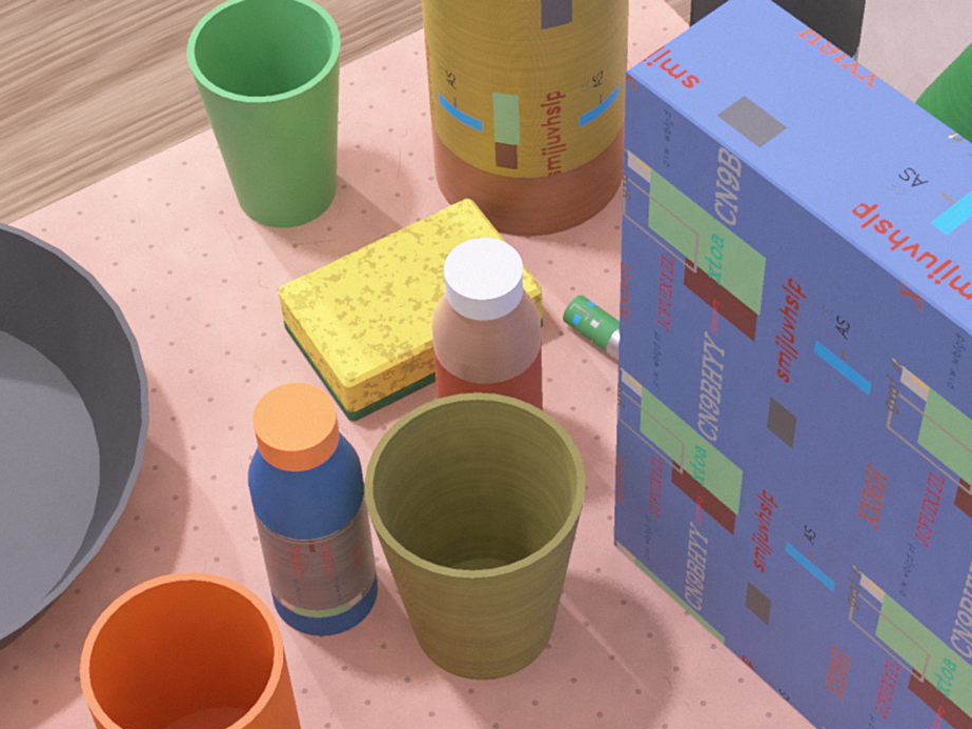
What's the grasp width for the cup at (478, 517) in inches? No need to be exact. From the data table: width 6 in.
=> 6
